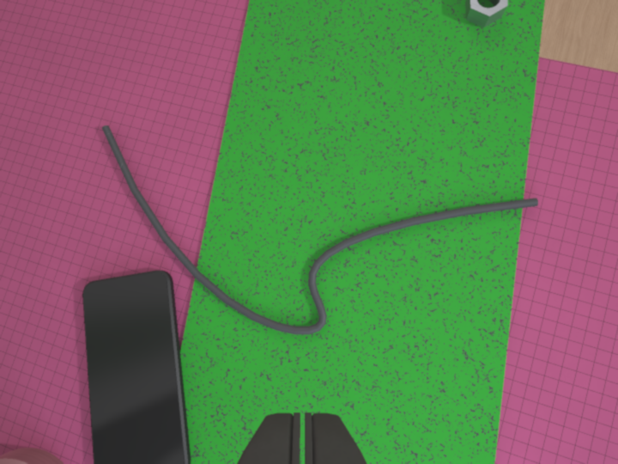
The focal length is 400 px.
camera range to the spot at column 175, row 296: 30.7 centimetres.
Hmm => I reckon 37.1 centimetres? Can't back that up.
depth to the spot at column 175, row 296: 30.7 centimetres.
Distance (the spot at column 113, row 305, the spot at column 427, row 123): 27.1 centimetres.
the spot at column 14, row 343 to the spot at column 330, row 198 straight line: 27.5 centimetres.
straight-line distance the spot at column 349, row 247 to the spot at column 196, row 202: 12.5 centimetres.
